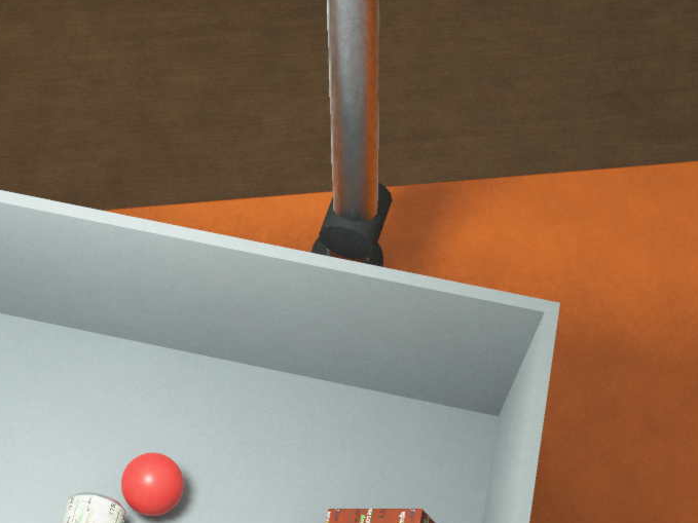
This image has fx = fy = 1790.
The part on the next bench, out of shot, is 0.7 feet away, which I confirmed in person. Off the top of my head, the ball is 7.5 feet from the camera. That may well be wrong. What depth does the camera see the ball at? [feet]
Roughly 5.2 feet
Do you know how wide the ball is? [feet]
Roughly 0.2 feet
